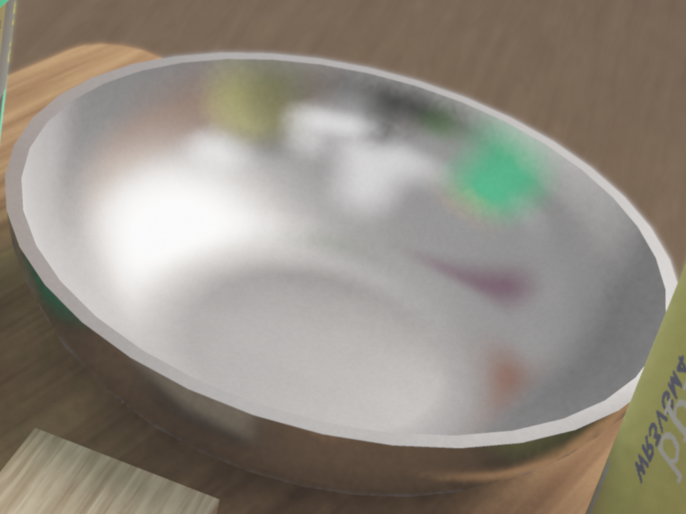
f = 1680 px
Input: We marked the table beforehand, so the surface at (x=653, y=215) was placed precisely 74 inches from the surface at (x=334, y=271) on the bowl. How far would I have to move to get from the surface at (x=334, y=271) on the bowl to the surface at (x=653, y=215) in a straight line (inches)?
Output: It comes to 74 inches.
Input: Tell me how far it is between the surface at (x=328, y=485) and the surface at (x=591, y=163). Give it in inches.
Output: It comes to 80.5 inches.
